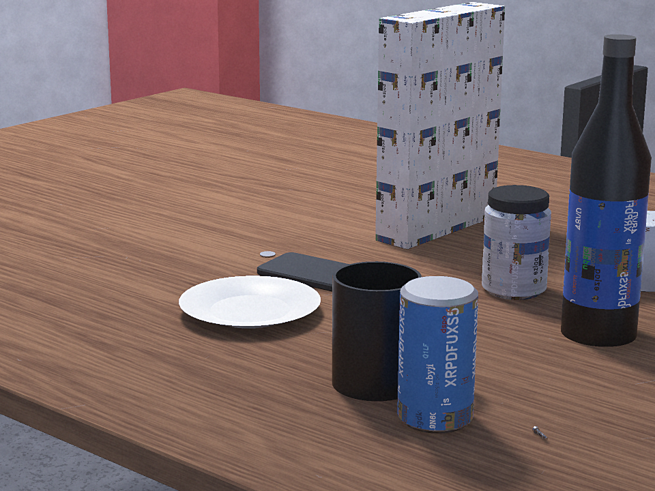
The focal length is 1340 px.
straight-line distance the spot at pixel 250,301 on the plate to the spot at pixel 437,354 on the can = 36.1 cm
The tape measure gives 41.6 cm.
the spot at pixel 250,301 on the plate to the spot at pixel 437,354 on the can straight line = 41.6 cm
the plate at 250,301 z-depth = 165.4 cm
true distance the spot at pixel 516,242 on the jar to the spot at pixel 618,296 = 17.4 cm
